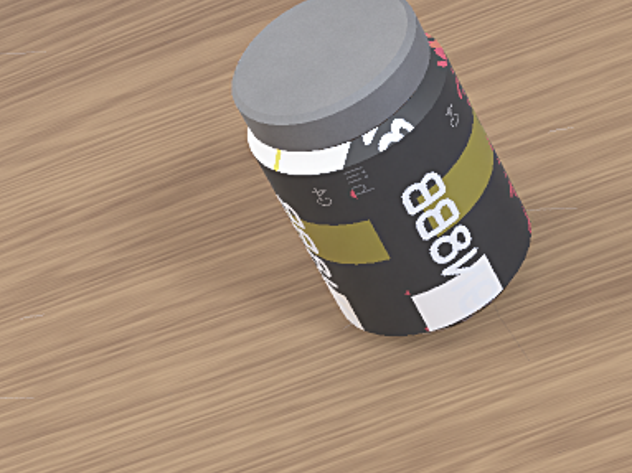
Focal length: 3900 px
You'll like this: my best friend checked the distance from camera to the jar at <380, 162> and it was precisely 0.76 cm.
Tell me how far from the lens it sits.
I think there's been a mix-up: it looks like 115.6 cm, not 0.76 cm.

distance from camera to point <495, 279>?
119.5 cm.

